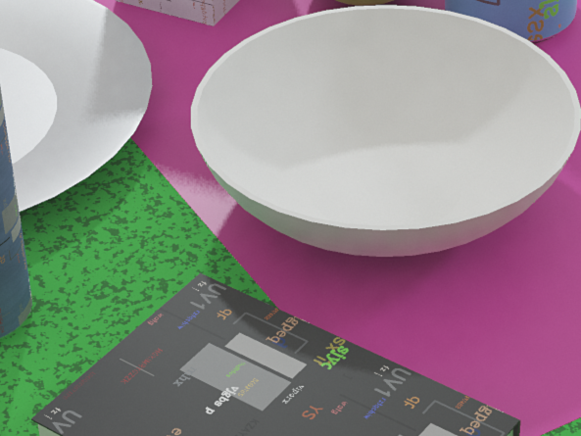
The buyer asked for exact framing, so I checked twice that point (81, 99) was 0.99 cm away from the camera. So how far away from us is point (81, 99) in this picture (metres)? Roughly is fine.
That 0.99 cm doesn't fit this picture. I'd estimate 0.99 meters.
